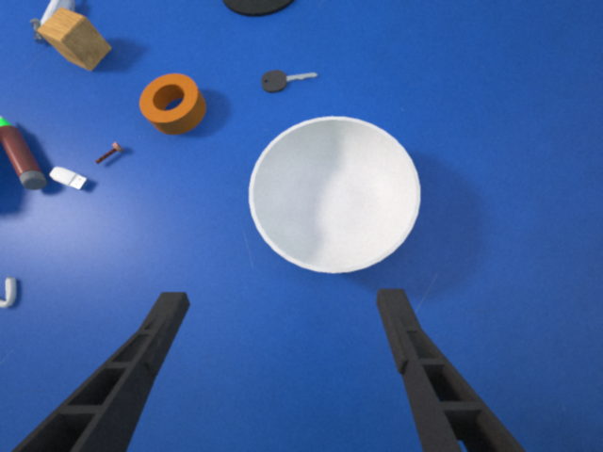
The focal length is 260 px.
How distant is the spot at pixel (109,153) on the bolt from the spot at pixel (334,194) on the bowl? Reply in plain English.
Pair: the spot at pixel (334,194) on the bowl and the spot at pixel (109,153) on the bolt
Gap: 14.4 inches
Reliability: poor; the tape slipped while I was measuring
Around 8.8 inches.
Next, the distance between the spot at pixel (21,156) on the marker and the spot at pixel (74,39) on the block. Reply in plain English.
Approximately 5.3 inches.
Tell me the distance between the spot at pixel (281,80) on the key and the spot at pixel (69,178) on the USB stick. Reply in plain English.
Approximately 9 inches.
